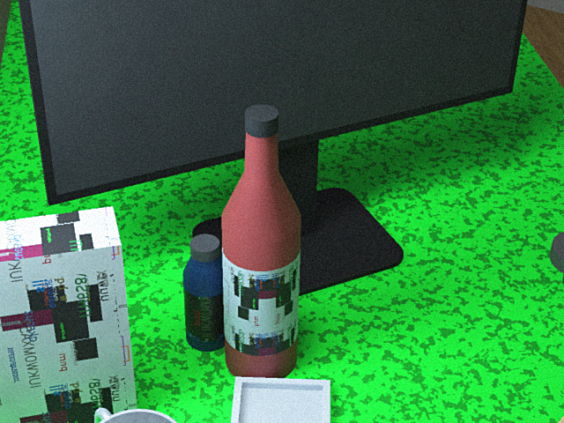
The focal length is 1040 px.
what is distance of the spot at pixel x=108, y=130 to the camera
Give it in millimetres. 1047
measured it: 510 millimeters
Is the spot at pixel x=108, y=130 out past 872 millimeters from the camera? no
